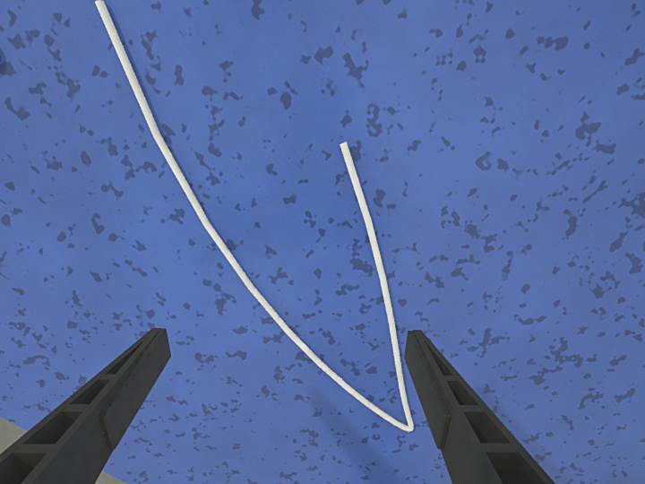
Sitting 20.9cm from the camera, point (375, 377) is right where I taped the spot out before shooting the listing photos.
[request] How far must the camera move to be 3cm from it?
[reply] 17.9cm
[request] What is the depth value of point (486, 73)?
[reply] 14.7cm
